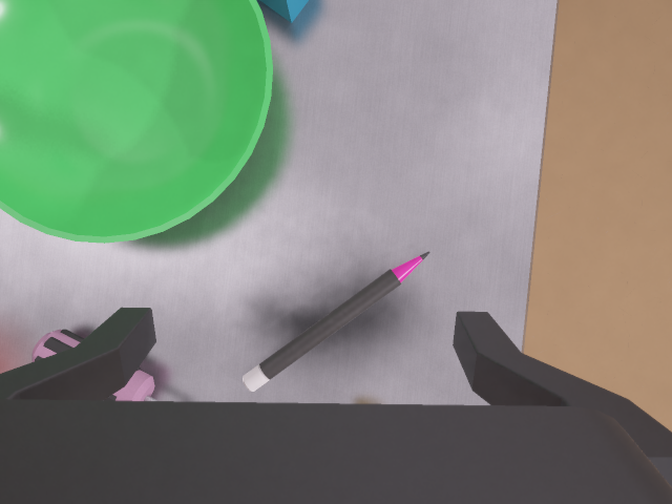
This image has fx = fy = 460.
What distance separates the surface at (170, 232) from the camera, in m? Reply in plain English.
It's about 0.243 m away.
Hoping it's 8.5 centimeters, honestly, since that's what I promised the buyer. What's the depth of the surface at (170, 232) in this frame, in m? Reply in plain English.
Roughly 0.243 m from the viewpoint.
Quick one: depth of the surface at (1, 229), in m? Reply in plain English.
0.246 m from the camera.
